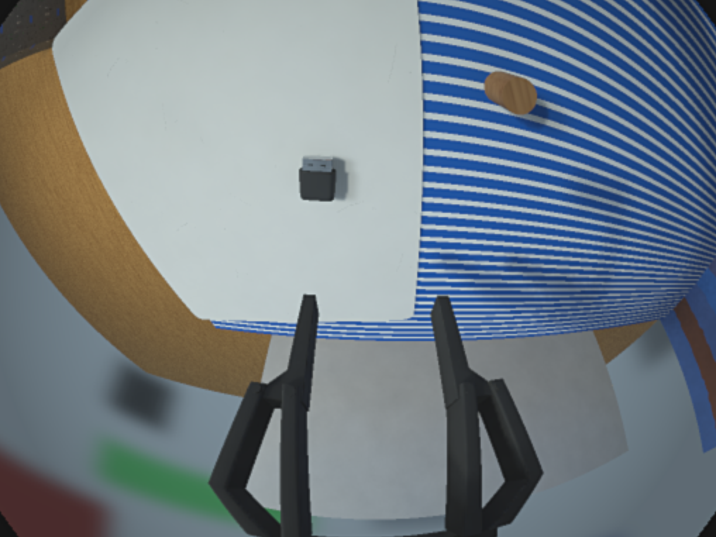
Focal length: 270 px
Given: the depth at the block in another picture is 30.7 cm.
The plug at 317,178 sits 17.6 cm from the camera.
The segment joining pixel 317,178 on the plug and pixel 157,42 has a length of 16.3 cm.
